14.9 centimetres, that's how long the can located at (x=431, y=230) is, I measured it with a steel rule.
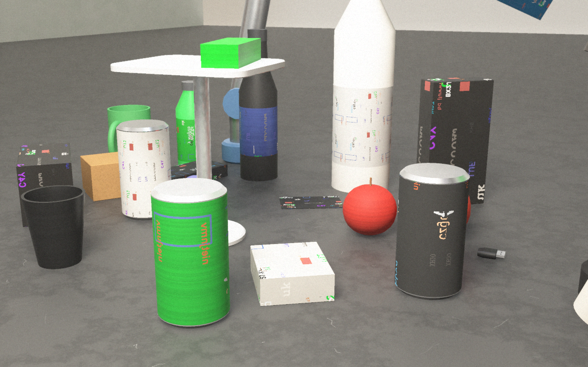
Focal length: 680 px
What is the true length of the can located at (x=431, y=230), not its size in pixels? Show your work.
Real size ~ 14.9 cm (as stated)
So the length is 14.9 cm.
